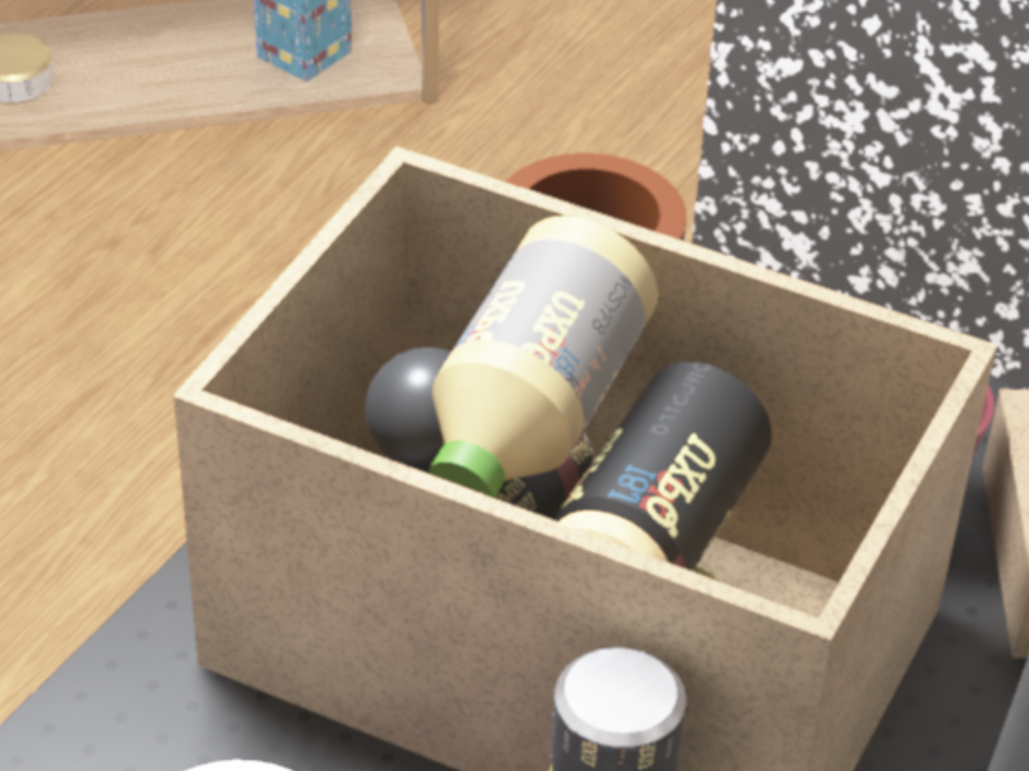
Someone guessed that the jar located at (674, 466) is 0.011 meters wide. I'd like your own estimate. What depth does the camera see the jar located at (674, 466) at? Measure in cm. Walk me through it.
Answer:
True size ≈ 6.1 cm
Endpoints: (616, 431), (733, 504)
Apparent size = √((733 − 616)² + (504 − 431)²) = 138 px
Focal length ≈ 2540 px
Distance = focal length × true size ÷ apparent size = 2540 × 6.1 ÷ 138 = 112.3 cm
